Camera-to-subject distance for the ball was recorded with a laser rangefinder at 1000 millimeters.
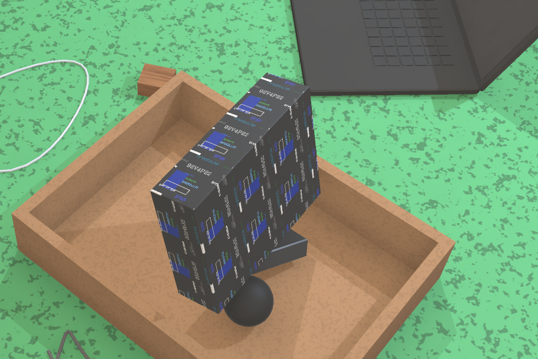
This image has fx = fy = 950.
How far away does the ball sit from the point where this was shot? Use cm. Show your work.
Depth ≈ 100.0 cm (your figure)
So the depth is 100.0 cm.
